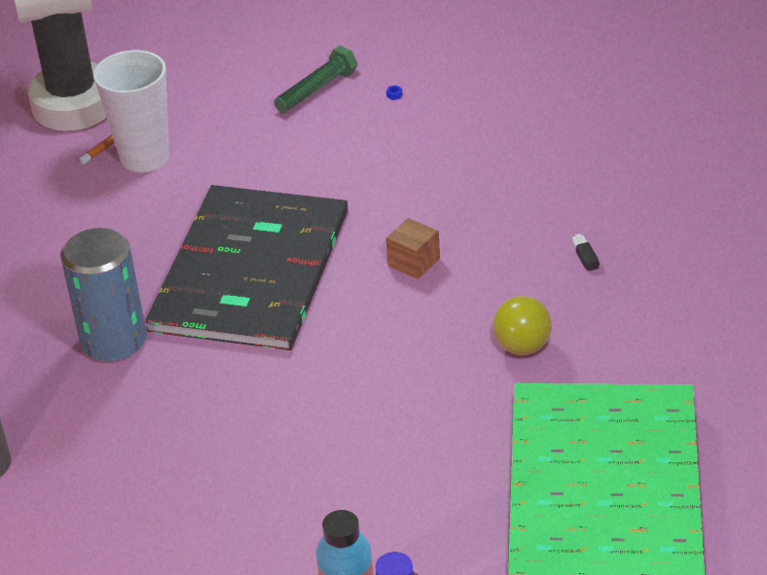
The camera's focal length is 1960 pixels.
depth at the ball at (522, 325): 1.86m
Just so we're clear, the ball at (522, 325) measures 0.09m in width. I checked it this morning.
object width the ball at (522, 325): 0.09m
